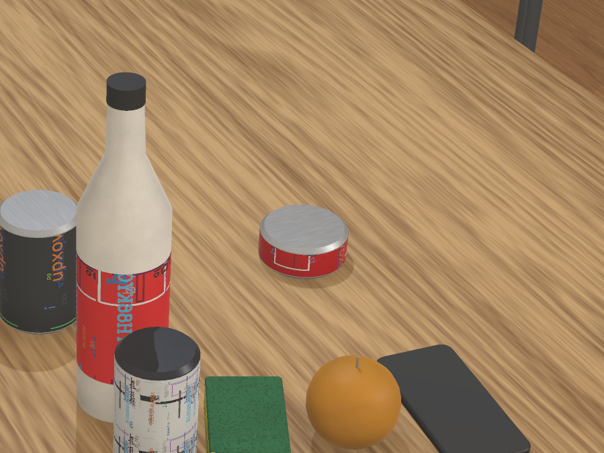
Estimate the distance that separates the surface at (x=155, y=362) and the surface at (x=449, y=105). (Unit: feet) My estimate is 2.4ft.
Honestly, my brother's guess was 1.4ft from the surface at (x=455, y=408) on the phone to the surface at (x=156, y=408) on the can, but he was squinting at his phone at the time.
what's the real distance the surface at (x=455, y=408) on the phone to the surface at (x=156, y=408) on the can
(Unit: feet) Somewhere around 0.9ft.
